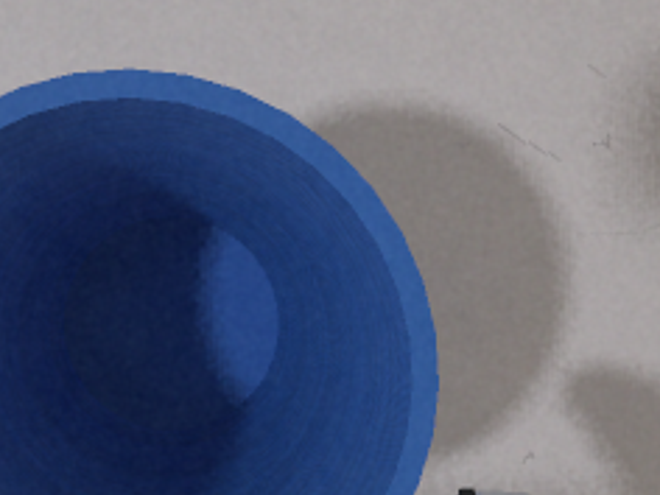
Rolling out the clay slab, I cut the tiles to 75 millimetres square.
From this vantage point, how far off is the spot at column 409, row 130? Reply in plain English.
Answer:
I'd say 188 millimetres.
